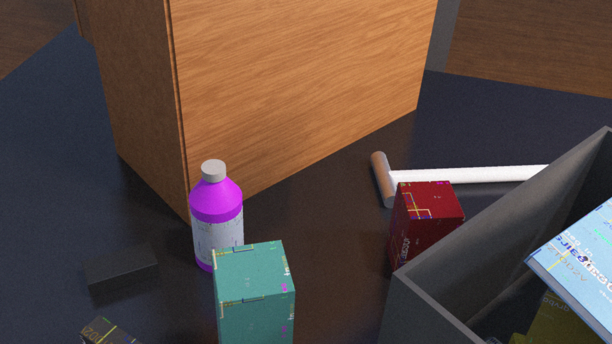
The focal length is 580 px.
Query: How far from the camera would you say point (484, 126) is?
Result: ~108.7 cm.
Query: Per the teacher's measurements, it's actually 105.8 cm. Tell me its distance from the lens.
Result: 105.8 cm.
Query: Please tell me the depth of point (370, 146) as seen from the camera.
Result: ~99.6 cm.
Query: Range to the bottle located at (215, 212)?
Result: ~70 cm.
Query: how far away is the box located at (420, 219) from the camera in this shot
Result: ~69.6 cm.
